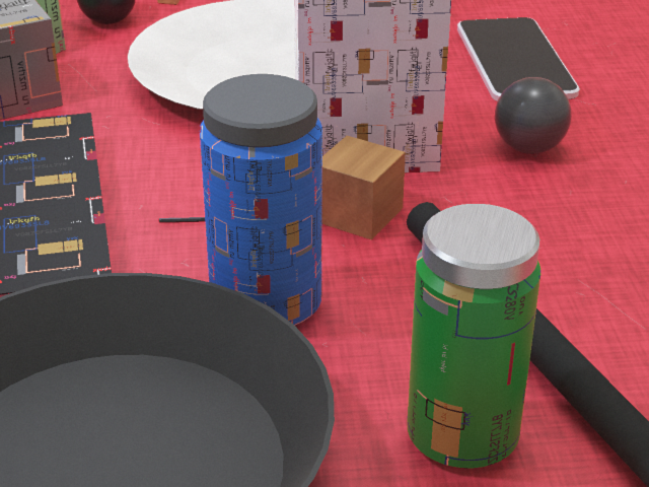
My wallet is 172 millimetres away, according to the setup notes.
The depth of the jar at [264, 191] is 674 millimetres.
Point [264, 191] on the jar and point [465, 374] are 160 millimetres apart.
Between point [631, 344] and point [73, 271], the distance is 348 millimetres.
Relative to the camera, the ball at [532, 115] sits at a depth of 883 millimetres.
